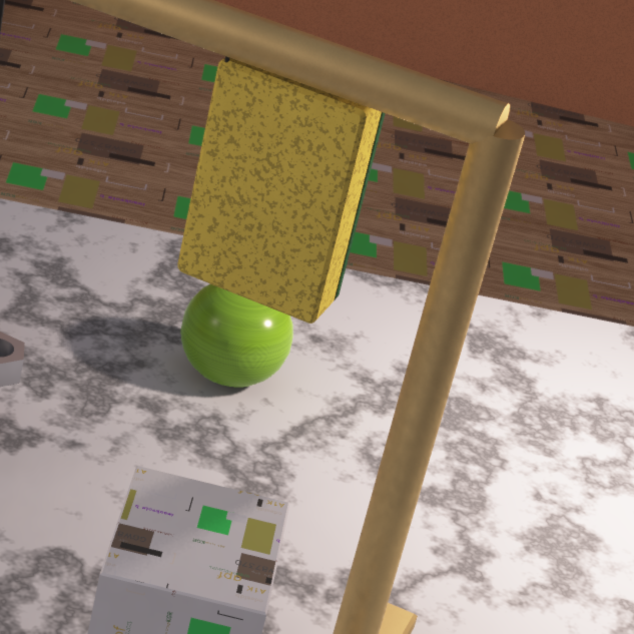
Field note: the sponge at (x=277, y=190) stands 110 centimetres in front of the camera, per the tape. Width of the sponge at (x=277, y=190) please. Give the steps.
Distance = 110.0 cm, as given
Opposite edges: (196, 172), (358, 213)
Apparent size = √((358 - 196)² + (213 - 172)²) = 167 px
Focal length ≈ 2000 px
Physical size = distance × apparent size / focal length = 110.0 × 167 / 2000 = 9.2 cm
